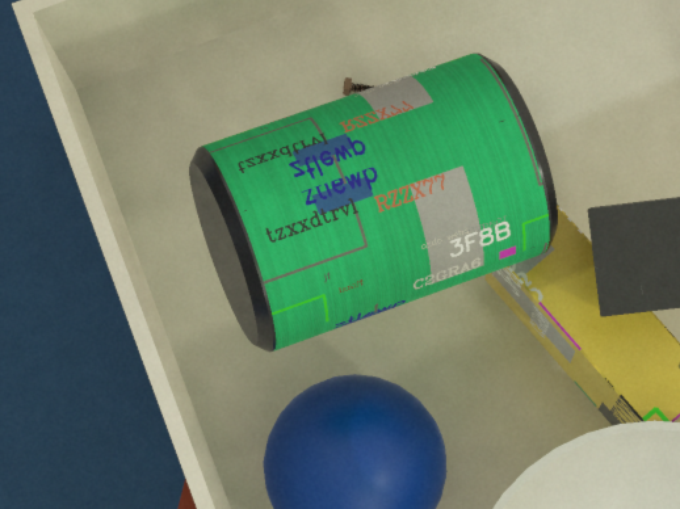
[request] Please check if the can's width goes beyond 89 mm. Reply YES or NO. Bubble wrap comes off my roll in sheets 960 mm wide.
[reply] NO.
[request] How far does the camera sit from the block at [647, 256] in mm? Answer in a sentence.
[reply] Its depth is about 888 mm.
